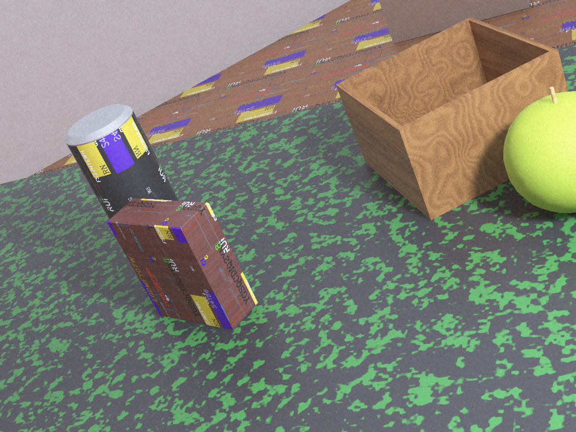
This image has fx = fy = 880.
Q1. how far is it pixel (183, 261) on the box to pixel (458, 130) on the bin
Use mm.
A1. Around 201 millimeters, point to point.

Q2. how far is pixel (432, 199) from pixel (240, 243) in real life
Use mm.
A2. approx 160 millimeters

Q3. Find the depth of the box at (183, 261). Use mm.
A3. Maybe 566 millimeters.

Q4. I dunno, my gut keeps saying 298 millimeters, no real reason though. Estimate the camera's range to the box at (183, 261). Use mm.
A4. 566 millimeters from the camera.

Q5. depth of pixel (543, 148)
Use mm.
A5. Pixel (543, 148) sits about 518 millimeters away.

